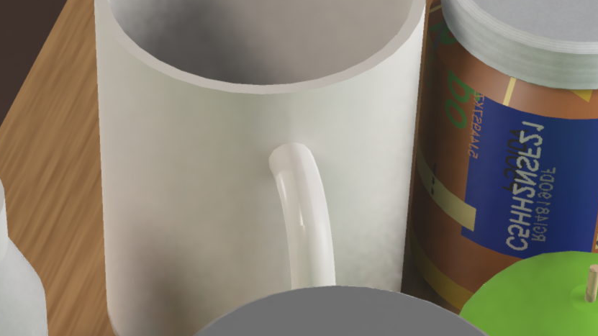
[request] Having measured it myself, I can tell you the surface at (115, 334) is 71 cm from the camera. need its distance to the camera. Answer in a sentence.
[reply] Along the camera's viewing axis, the surface at (115, 334) is 71 cm out.
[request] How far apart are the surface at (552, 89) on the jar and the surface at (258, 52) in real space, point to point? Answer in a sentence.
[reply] A straight line from the surface at (552, 89) on the jar to the surface at (258, 52) would be 10.8 cm long.
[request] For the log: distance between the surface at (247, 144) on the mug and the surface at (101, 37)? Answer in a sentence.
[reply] The direct distance between the surface at (247, 144) on the mug and the surface at (101, 37) works out to 5.3 cm.
